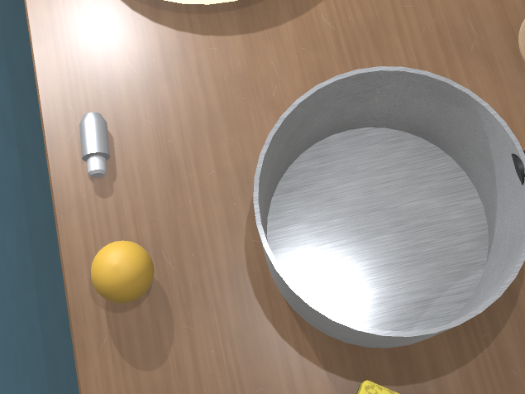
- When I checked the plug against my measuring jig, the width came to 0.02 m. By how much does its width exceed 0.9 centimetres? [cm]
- 1.1 centimetres
